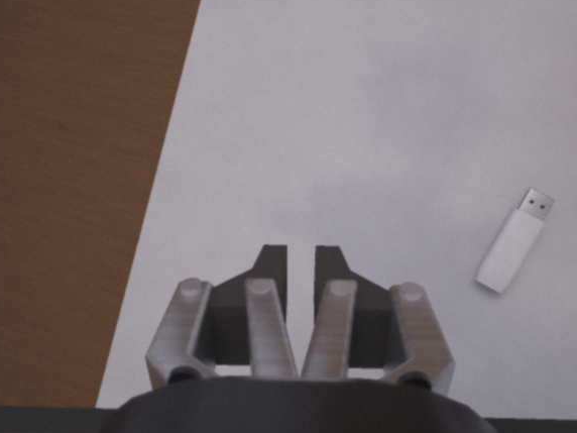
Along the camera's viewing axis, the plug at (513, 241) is 208 millimeters out.
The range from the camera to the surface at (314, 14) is 246 millimeters.
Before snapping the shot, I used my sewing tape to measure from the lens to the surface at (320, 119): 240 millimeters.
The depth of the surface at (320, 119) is 240 millimeters.
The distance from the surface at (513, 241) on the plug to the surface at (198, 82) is 191 millimeters.
